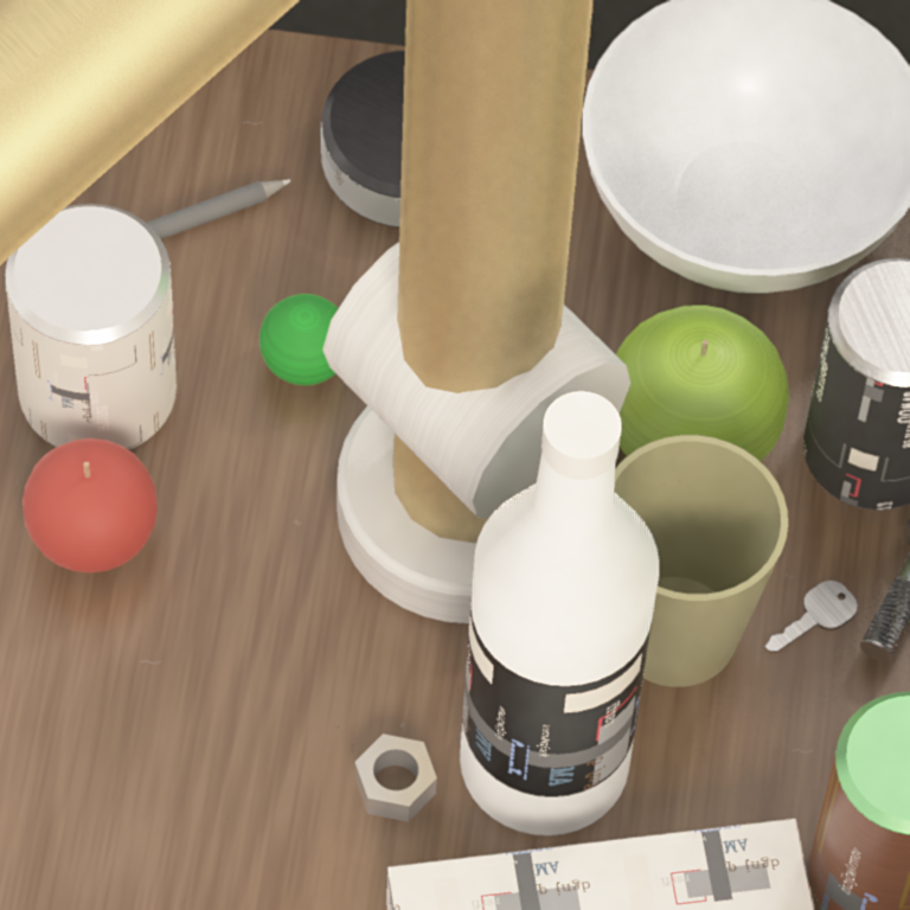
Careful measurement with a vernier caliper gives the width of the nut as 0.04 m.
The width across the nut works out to 0.04 m.
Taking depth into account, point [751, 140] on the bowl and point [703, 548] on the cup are 0.27 m apart.
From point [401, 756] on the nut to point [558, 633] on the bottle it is 0.21 m.
